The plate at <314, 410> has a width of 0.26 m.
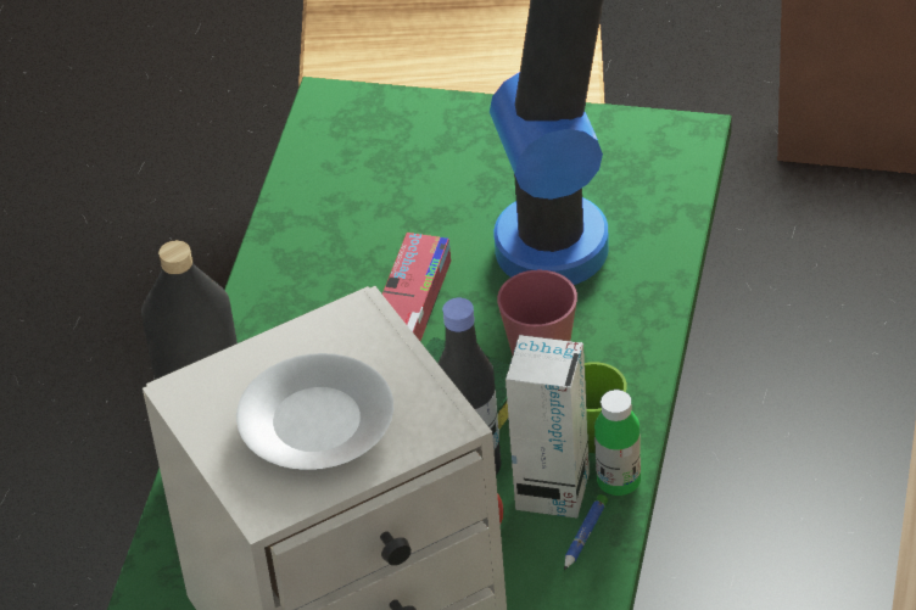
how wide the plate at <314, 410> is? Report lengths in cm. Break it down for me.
Real size = 26.0 cm (from the question)
So the width is 26.0 cm.
